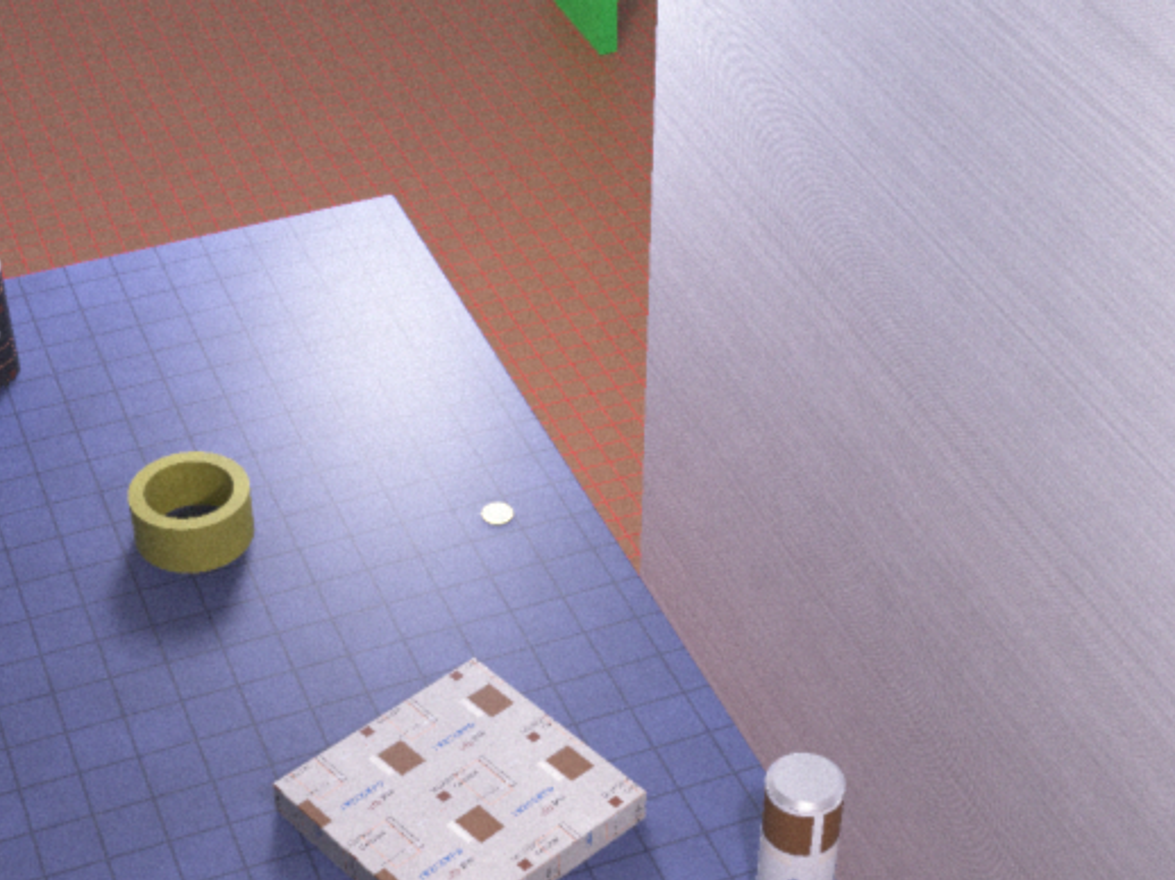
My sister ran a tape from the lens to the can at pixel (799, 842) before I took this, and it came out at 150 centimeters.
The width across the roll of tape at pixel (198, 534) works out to 10 centimeters.
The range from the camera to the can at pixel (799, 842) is 150 centimeters.
